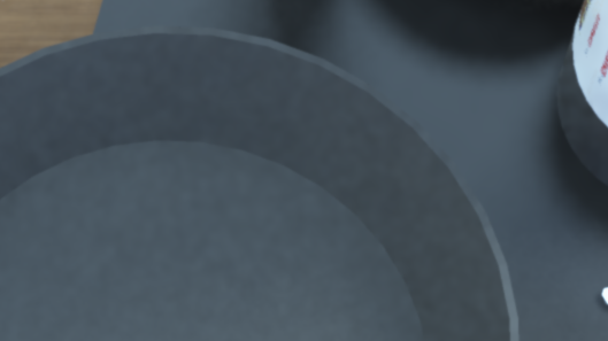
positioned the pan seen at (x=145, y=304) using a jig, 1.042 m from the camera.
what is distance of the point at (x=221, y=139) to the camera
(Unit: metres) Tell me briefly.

It's 1.068 m away.

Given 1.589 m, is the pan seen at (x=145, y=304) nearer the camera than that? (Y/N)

Y

